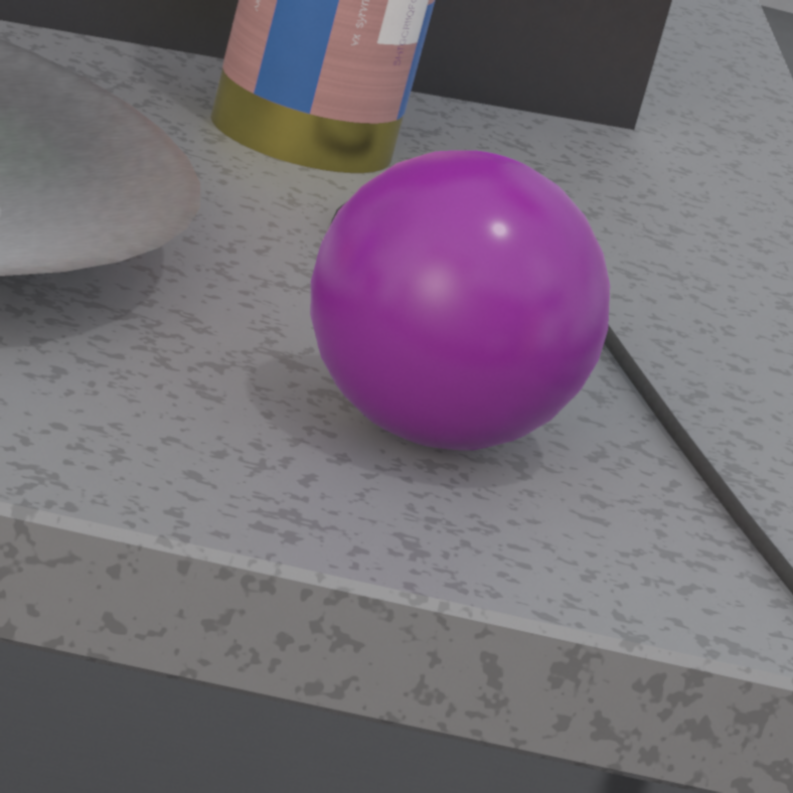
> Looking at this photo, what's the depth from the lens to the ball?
28 inches.
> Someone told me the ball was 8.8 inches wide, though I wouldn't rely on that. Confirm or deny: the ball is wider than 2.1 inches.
Yep.
